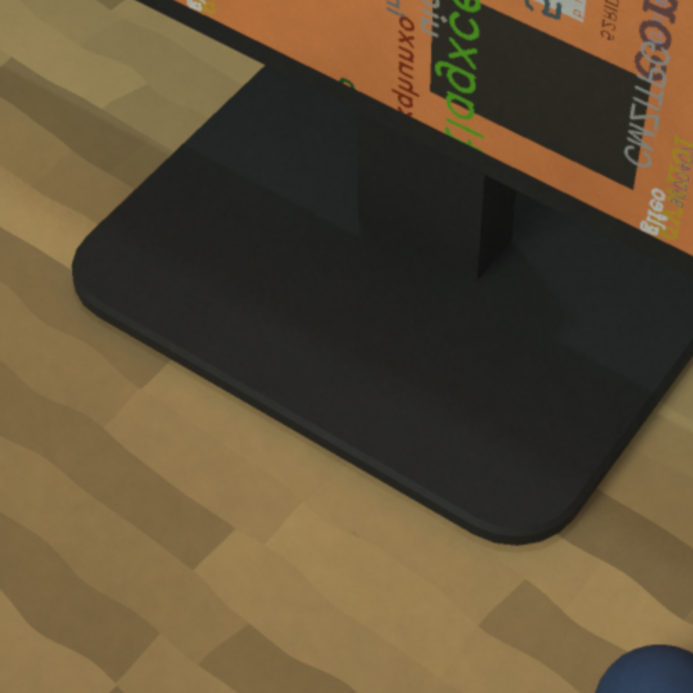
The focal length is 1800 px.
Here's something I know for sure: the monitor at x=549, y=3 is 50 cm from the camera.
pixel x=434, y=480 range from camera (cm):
57.9
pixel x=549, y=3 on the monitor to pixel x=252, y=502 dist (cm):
19
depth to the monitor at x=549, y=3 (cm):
50
